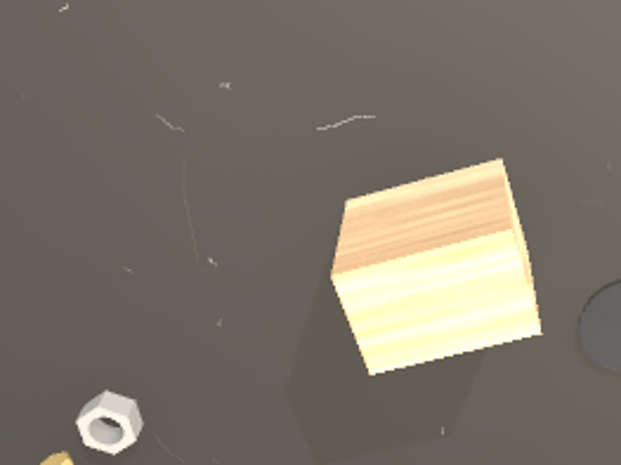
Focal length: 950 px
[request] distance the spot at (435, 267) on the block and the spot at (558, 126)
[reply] Roughly 45 mm in a straight line.
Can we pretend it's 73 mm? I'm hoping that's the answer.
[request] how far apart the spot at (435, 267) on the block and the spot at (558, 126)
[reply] Roughly 45 mm in a straight line.
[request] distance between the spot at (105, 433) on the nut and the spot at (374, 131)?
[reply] Straight line: 104 mm.
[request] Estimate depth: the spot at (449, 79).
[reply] The spot at (449, 79) sits about 192 mm away.
